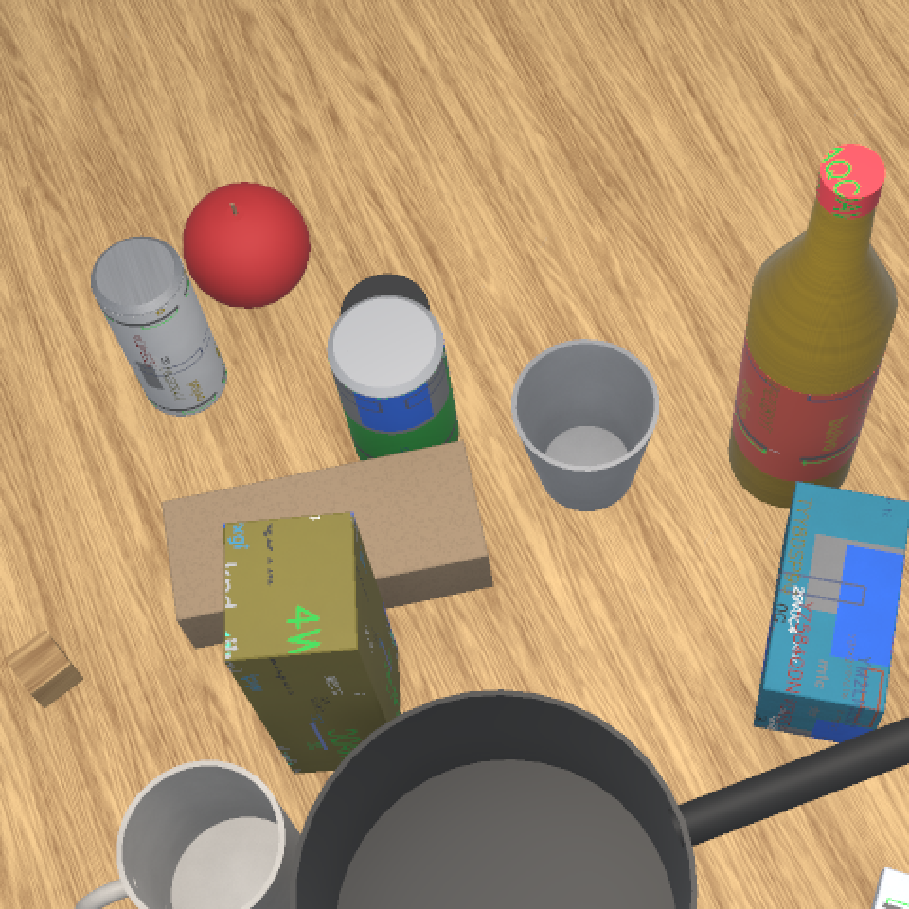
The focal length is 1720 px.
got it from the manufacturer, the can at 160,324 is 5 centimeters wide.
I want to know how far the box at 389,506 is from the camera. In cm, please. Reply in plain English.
The camera is 99.1 centimeters from the box at 389,506.
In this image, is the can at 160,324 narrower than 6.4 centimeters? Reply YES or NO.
YES
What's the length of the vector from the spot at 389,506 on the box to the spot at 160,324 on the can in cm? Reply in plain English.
Straight line: 16.6 centimeters.
